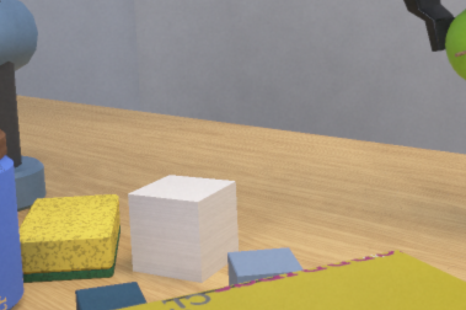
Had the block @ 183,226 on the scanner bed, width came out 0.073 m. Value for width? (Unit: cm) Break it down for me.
True size = 7.3 cm (as stated)
So the width is 7.3 cm.
